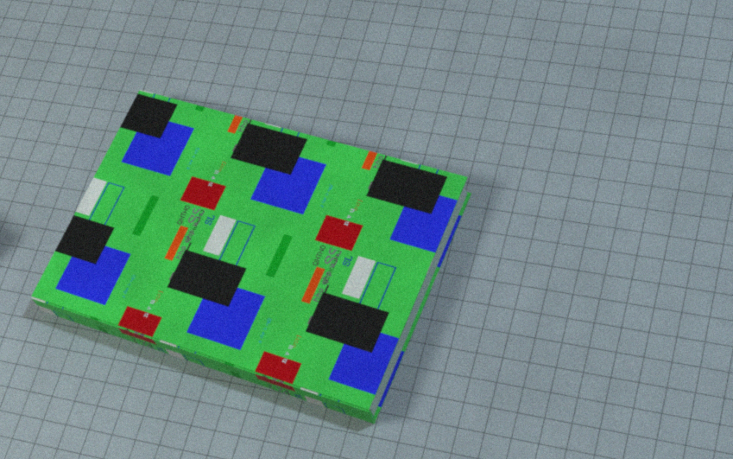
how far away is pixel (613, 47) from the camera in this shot ~89.5 cm
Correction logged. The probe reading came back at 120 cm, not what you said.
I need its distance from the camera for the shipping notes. 120 cm
